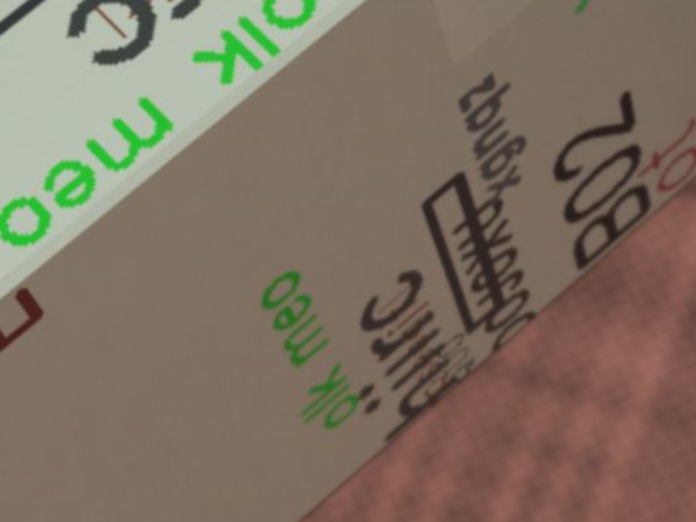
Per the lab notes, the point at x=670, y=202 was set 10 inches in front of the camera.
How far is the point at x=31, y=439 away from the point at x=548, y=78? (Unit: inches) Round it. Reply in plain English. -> I get 2 inches.
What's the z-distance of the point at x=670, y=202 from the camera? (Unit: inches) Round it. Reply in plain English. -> 10 inches.
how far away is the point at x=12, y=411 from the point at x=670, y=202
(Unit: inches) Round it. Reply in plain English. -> I get 3 inches.
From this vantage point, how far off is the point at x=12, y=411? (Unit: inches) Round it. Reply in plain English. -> 8 inches from the camera.
